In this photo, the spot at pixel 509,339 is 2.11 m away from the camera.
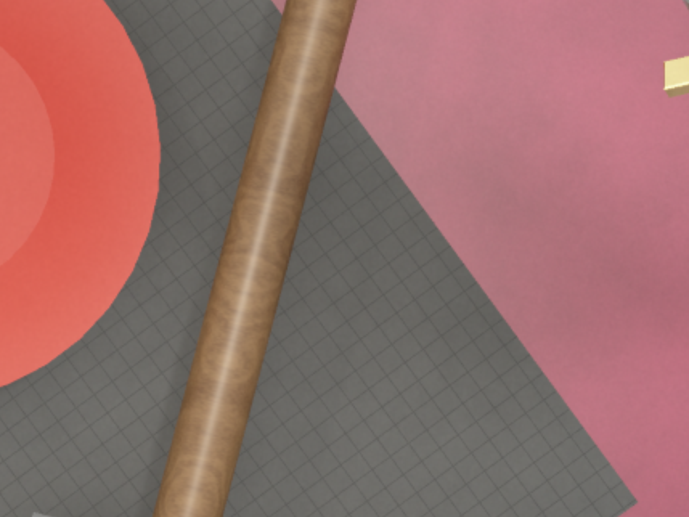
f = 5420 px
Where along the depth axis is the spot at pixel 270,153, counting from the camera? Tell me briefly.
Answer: The camera sees the spot at pixel 270,153 at a depth of 2.08 m.
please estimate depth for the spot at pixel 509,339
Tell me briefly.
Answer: Seen from the camera, the spot at pixel 509,339 lies at a depth of 2.11 m.
